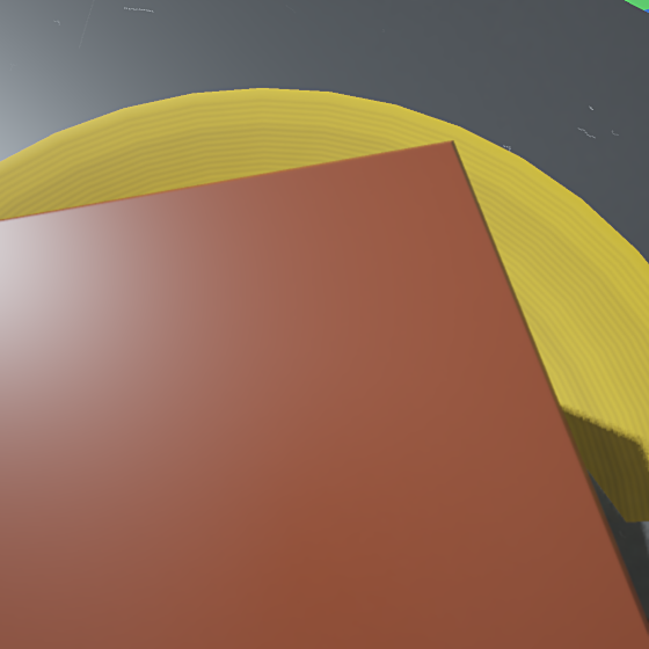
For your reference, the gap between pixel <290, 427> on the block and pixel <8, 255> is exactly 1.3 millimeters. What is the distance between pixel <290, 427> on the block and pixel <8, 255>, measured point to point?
I think there's been a mix-up: it looks like 39 millimeters, not 1.3 millimeters.
